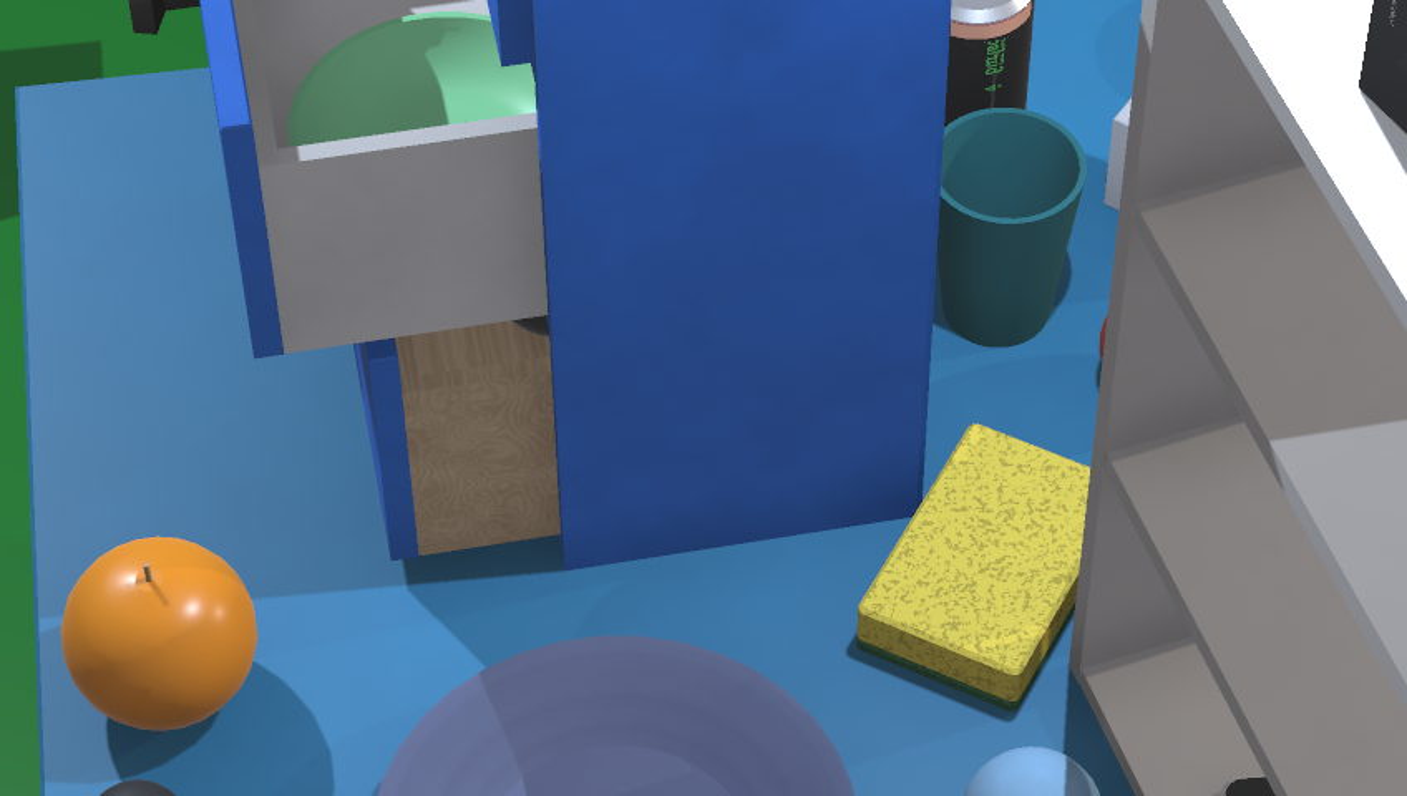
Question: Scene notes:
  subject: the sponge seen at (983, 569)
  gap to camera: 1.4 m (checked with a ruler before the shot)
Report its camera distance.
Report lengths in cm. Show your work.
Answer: Distance ≈ 140.0 cm (as stated)
So the depth is 140.0 cm.
